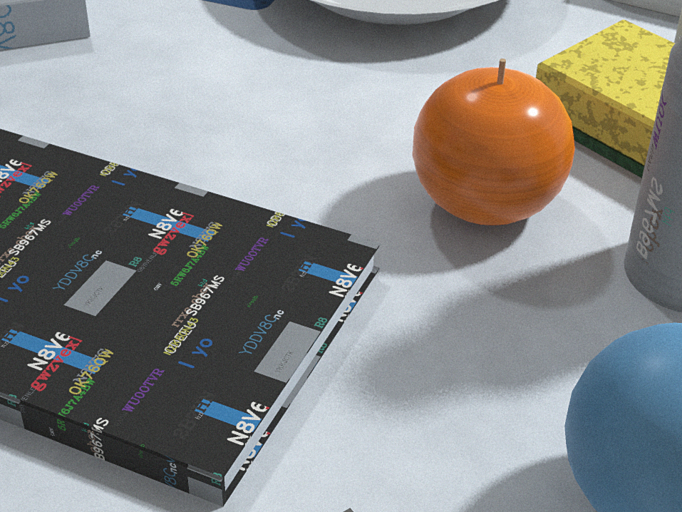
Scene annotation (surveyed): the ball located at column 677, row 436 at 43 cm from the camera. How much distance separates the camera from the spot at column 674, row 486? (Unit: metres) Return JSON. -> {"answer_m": 0.432}
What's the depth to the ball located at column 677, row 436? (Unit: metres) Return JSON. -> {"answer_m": 0.43}
